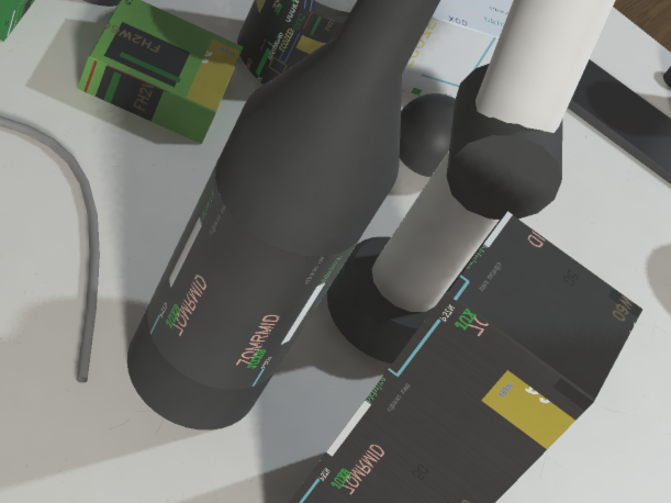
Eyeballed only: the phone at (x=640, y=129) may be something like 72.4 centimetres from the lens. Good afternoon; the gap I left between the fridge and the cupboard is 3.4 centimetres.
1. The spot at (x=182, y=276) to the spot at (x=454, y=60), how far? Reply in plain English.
Approximately 37 centimetres.
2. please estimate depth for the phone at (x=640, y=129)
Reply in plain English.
Roughly 101 centimetres.
